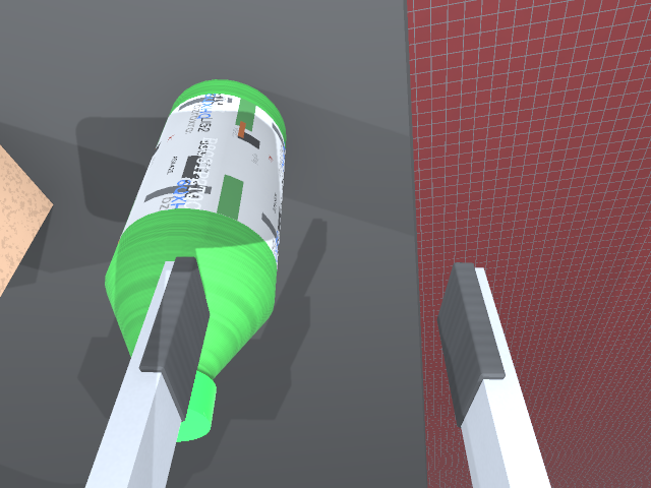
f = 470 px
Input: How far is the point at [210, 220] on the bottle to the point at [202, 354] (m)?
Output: Approximately 0.049 m
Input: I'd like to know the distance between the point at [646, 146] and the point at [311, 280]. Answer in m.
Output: Approximately 1.235 m
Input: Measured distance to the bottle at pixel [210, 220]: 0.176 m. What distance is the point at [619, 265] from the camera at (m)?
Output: Approximately 1.57 m
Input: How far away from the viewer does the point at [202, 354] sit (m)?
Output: Approximately 0.162 m
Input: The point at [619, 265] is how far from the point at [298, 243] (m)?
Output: Approximately 1.585 m
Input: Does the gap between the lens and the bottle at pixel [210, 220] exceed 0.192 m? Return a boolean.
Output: False
